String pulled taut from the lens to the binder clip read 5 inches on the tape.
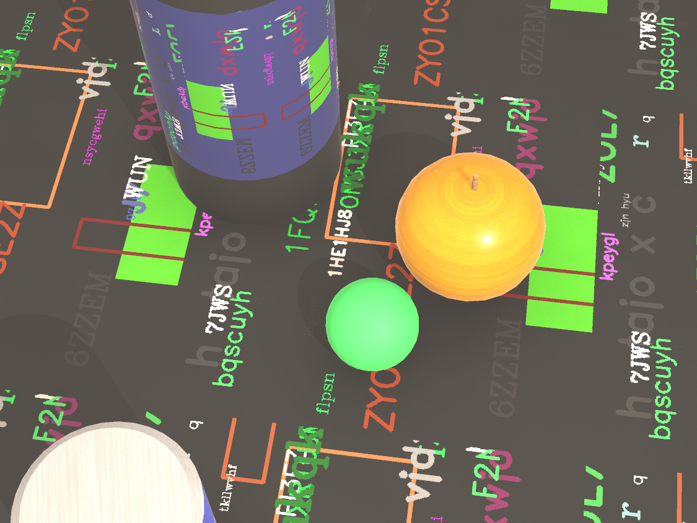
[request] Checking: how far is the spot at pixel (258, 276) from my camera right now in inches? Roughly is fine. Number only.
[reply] 23
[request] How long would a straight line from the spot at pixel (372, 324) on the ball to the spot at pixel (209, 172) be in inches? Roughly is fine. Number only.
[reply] 4
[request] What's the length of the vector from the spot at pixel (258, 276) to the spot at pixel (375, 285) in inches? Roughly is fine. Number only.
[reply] 3
